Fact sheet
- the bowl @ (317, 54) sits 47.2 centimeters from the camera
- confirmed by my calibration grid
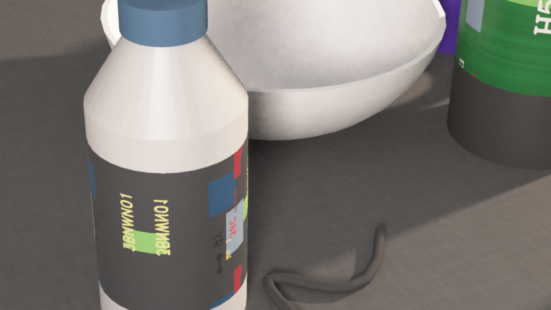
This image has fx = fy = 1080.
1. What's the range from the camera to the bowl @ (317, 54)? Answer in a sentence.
The depth is 47.2 centimeters.
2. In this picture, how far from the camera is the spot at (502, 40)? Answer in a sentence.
It's 38.4 centimeters away.
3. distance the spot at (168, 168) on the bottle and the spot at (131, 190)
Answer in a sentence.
I get 1.3 centimeters.
